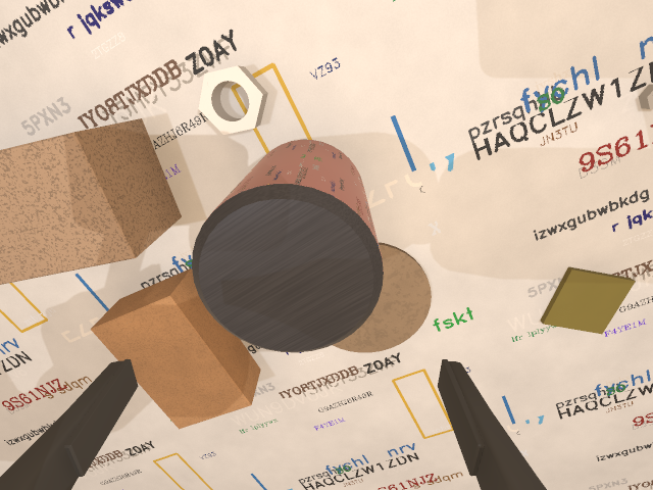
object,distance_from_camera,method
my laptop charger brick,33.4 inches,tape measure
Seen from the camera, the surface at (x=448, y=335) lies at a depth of 11 inches.
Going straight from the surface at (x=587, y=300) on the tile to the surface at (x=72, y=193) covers 12.8 inches.
